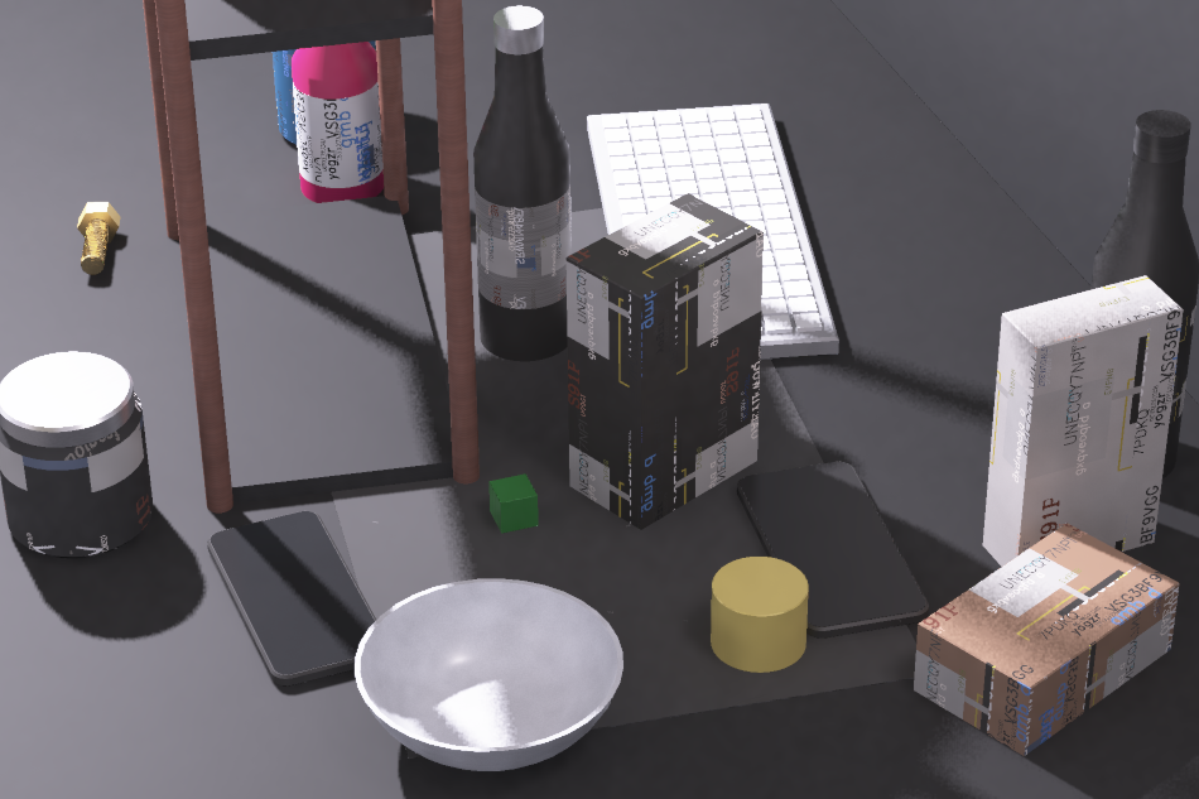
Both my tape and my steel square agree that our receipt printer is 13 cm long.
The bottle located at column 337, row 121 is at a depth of 213 cm.
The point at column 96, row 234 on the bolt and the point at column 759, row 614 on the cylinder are 61 cm apart.
